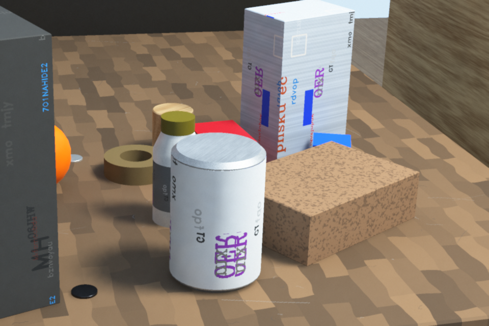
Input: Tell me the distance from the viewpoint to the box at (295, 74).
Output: The box at (295, 74) sits about 100.3 centimetres away.
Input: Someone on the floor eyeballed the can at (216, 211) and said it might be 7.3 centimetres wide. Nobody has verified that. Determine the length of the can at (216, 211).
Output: My estimate is 12.6 centimetres.
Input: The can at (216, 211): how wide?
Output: It measures about 7.2 centimetres.
